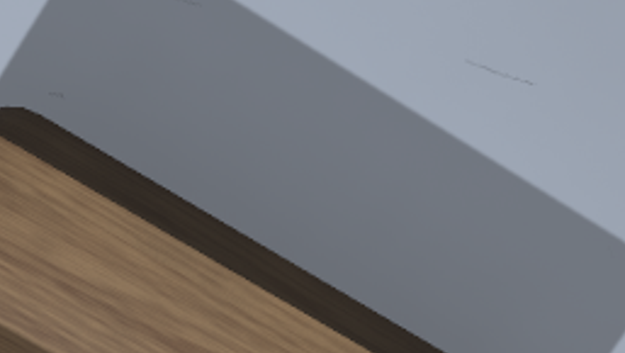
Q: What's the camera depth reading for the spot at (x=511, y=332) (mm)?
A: 265 mm, roughly.
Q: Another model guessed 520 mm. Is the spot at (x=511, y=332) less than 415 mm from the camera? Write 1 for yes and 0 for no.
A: 1
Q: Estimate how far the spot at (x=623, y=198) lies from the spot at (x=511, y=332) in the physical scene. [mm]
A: About 46 mm.
